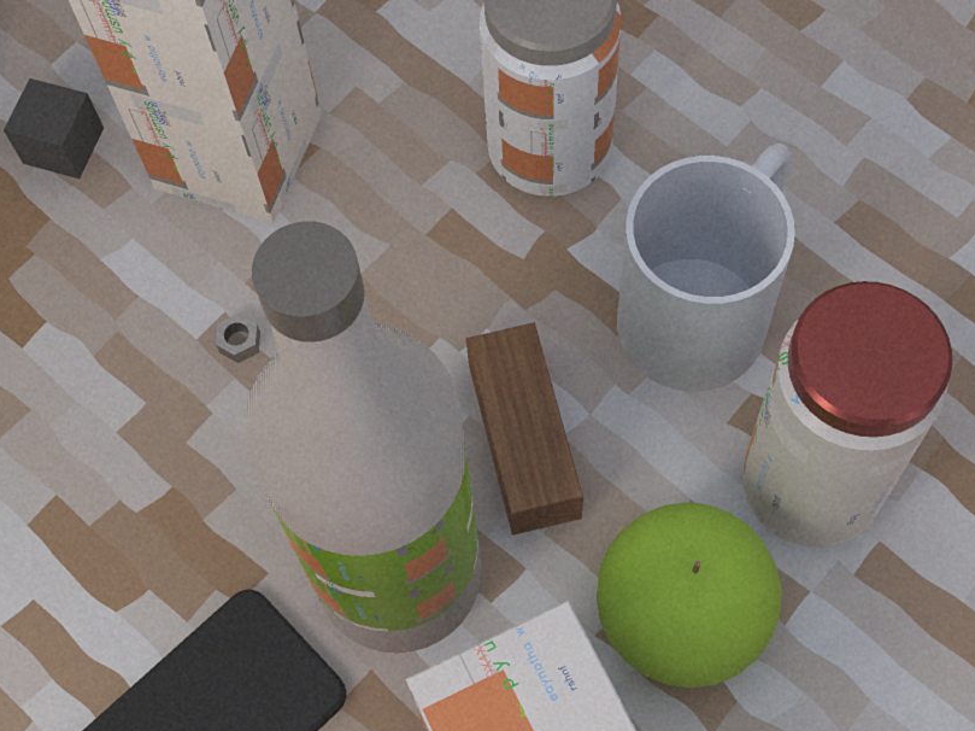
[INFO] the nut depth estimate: 761 mm
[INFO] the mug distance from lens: 761 mm
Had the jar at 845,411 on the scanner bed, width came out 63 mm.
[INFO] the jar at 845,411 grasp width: 63 mm
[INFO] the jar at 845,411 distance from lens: 581 mm
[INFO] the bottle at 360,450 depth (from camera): 509 mm
